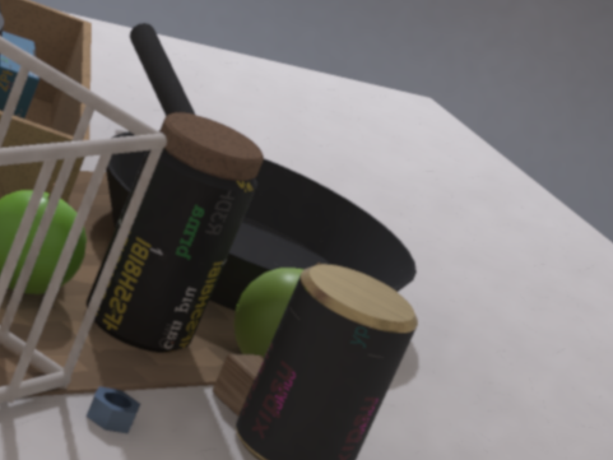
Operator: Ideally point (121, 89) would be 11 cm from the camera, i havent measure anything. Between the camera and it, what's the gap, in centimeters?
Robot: 176.3
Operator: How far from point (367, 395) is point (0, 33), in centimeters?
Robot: 39.1
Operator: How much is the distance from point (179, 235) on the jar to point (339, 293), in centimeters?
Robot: 12
